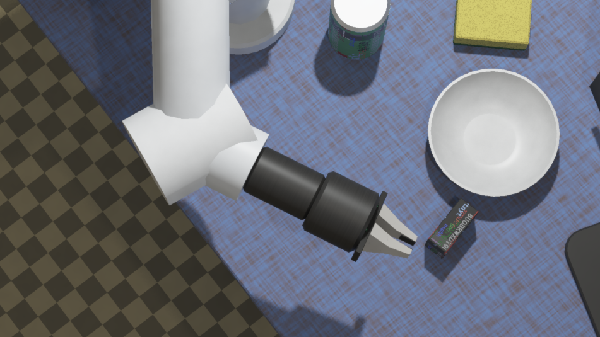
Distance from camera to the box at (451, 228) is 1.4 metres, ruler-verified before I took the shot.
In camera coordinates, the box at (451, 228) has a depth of 1.4 metres.
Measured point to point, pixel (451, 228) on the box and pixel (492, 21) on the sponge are 0.2 metres apart.
